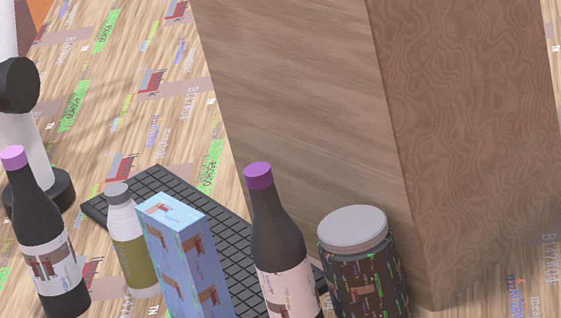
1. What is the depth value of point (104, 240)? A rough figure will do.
7 feet
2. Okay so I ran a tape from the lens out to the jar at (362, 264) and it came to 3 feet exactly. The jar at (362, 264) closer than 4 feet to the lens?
yes
